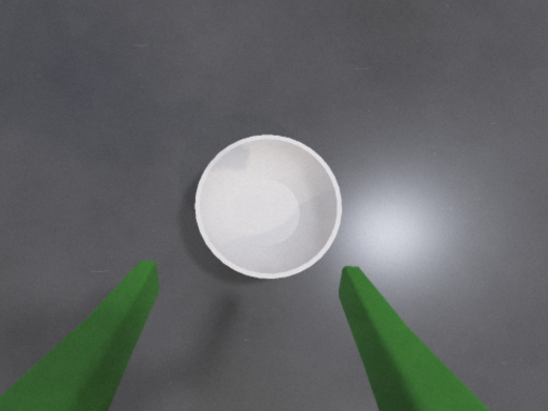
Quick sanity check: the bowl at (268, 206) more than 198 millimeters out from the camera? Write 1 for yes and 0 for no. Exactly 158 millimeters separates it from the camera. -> 0
